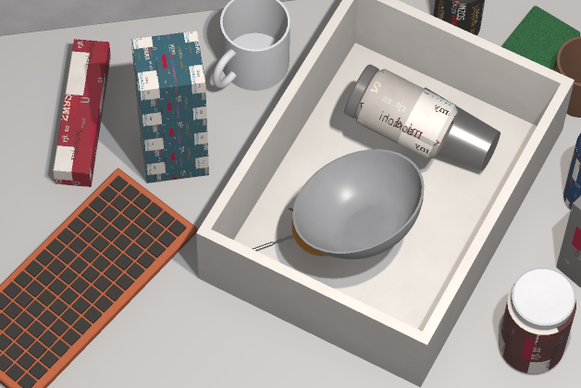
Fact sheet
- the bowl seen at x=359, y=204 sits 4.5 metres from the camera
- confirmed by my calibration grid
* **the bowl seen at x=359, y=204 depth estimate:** 4.5 metres
